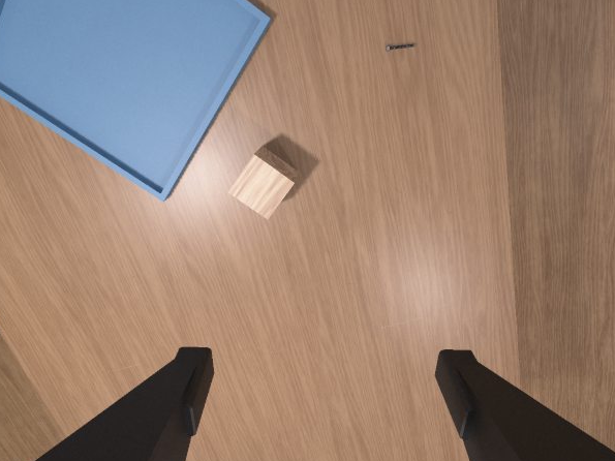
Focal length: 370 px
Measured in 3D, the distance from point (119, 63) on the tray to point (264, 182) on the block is 18.4 centimeters.
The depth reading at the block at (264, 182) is 35.3 centimeters.
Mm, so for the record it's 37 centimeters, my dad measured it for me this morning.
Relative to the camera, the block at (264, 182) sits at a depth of 37 centimeters.
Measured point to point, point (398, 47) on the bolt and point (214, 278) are 33.3 centimeters apart.
